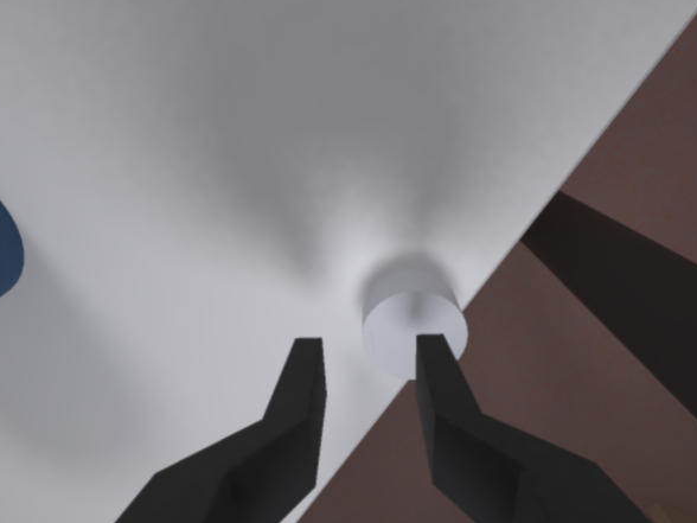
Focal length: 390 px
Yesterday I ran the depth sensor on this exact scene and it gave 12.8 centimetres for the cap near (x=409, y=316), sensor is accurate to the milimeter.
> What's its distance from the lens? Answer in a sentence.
That's 12.8 centimetres.
